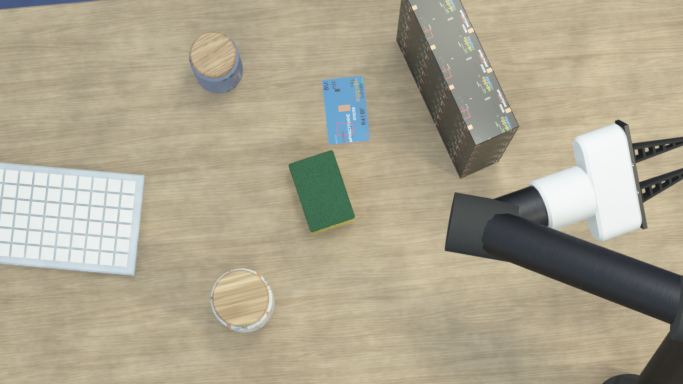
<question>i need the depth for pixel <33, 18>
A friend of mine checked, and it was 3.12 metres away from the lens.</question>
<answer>From what you told me, 3.12 metres.</answer>
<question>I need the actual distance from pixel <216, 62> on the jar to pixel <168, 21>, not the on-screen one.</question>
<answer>Straight line: 0.2 metres.</answer>
